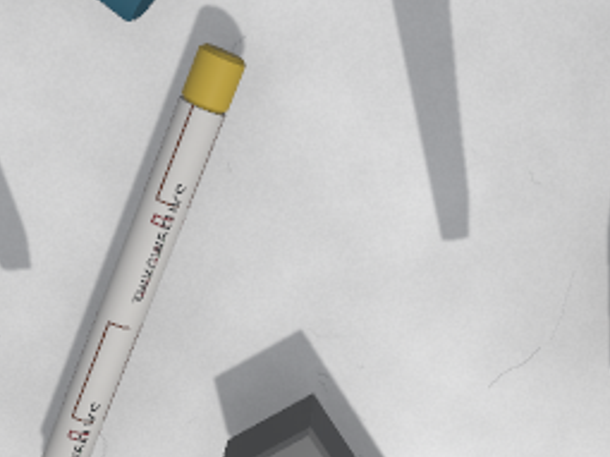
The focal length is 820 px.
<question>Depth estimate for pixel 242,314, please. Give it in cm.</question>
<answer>About 18.7 cm.</answer>
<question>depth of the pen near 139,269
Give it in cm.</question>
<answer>About 17.5 cm.</answer>
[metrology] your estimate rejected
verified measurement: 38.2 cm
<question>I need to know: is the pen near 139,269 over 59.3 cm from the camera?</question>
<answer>No.</answer>
